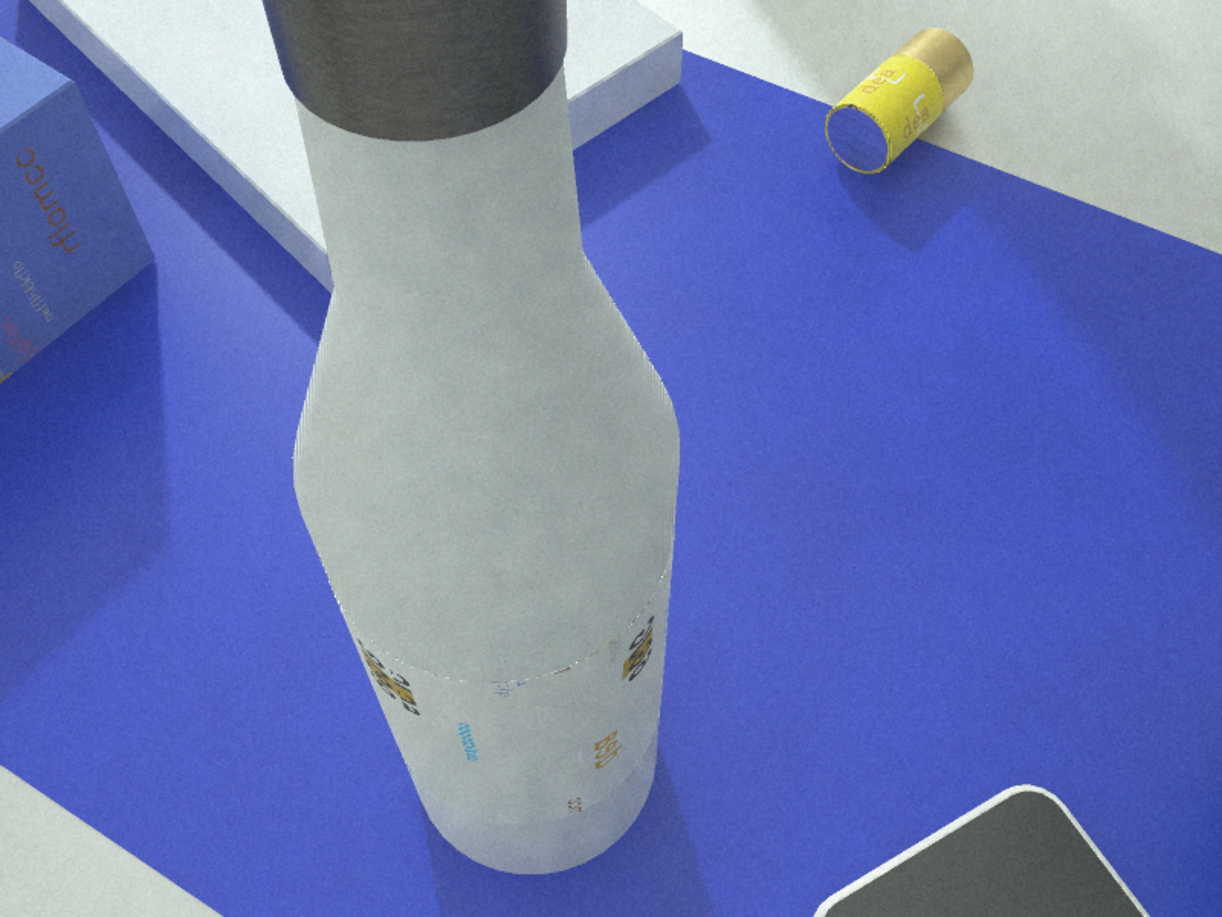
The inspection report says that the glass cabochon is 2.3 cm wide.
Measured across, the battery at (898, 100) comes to 2.4 cm.
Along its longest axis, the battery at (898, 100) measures 5.6 cm.
